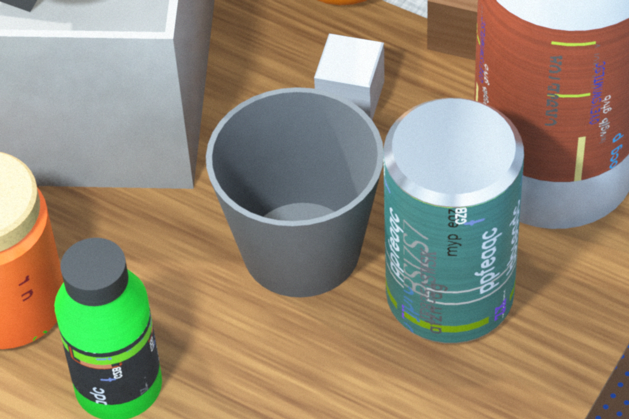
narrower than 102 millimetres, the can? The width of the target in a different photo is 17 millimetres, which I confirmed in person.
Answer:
yes
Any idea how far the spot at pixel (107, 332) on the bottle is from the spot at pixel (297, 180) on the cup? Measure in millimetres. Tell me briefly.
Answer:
Roughly 166 millimetres.
